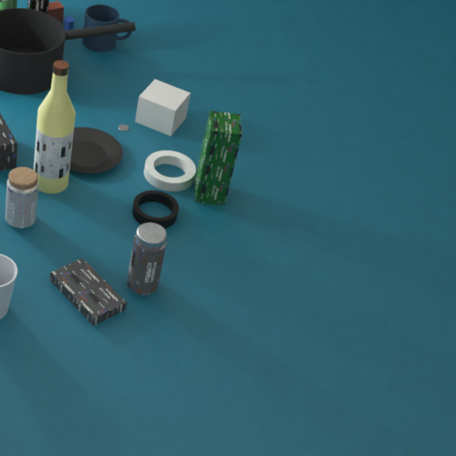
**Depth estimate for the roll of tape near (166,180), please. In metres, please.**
2.26 m

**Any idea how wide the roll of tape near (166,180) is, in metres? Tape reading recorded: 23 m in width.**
It looks closer to 0.11 m, so I'd double-check that 23 m.

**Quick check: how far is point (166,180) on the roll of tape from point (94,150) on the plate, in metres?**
0.19 m

